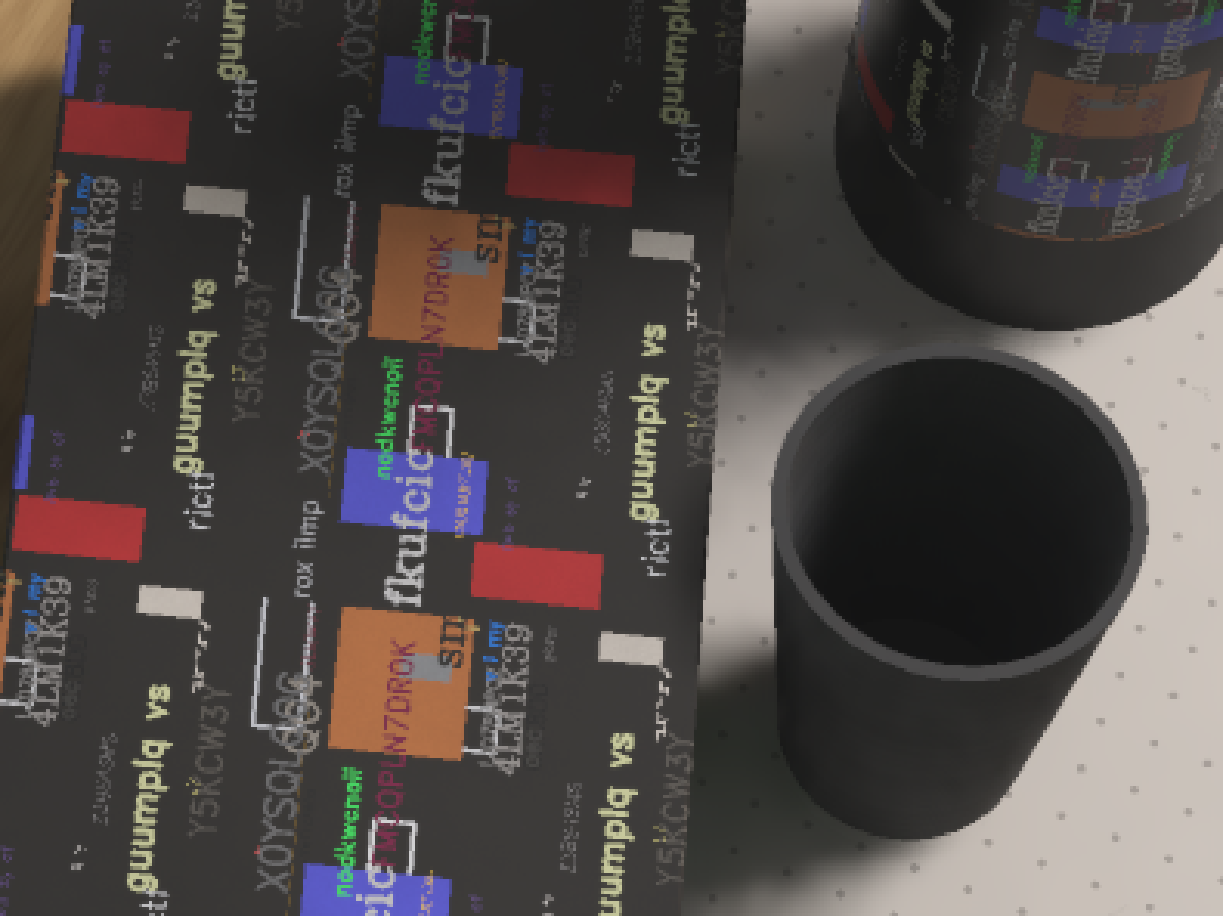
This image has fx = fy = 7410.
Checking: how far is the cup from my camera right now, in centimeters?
Roughly 152 centimeters from the viewpoint.
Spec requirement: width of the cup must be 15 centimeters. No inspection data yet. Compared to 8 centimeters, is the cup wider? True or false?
false
